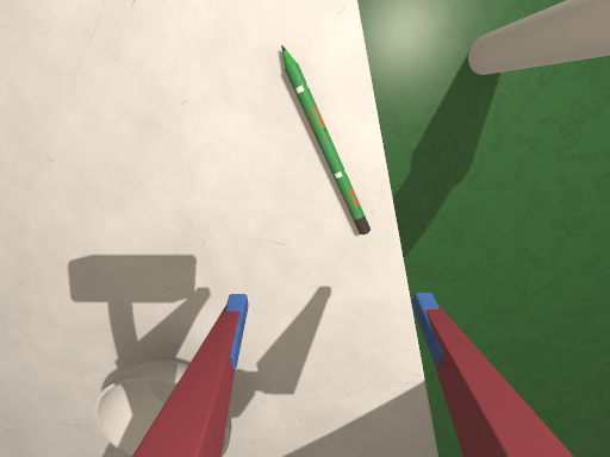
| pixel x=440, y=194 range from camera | 0.899 m |
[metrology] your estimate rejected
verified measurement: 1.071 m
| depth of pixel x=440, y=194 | 1.071 m |
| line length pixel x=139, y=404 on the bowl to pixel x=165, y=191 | 0.26 m |
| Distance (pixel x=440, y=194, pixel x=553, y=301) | 0.65 m |
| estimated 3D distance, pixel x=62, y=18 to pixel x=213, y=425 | 0.286 m |
